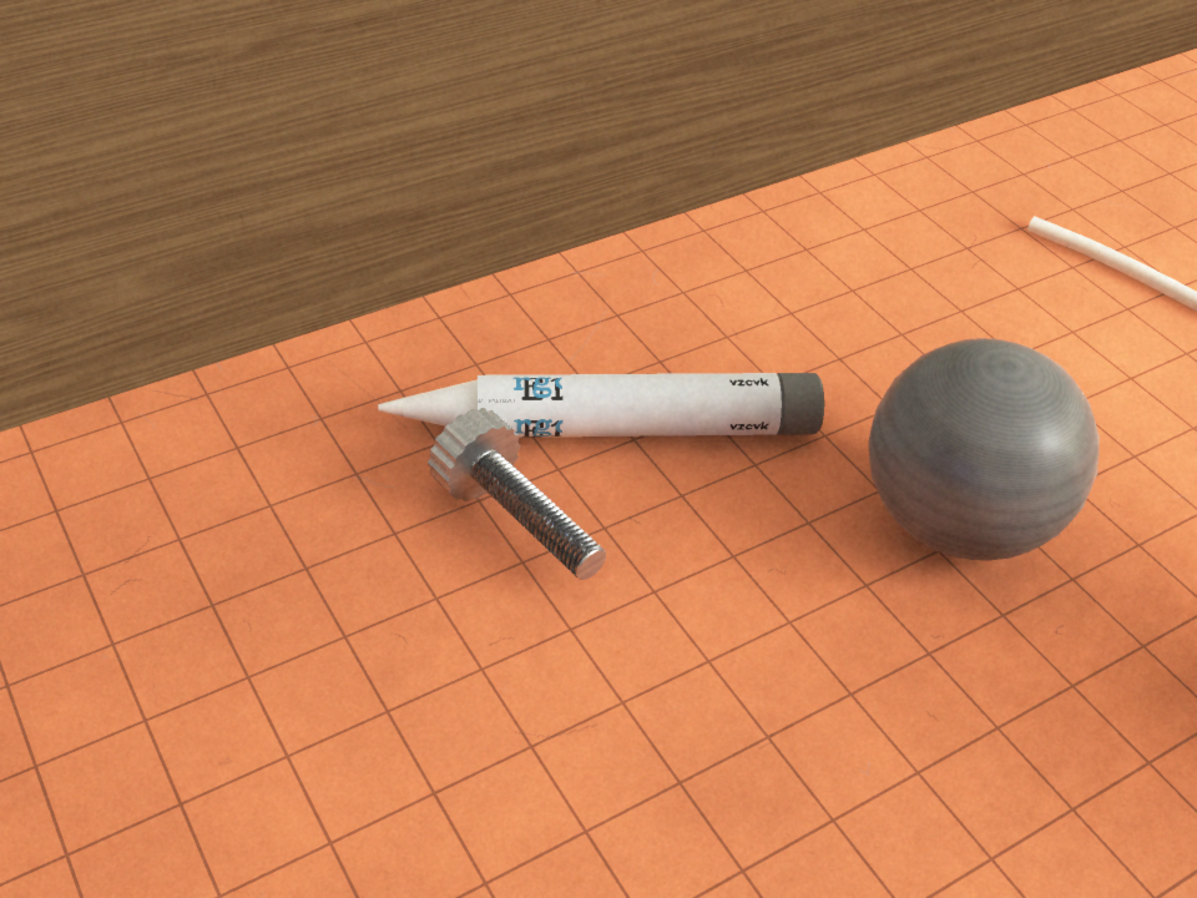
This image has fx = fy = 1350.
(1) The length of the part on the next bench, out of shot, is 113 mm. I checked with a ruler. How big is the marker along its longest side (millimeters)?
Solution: Approx. 123 mm
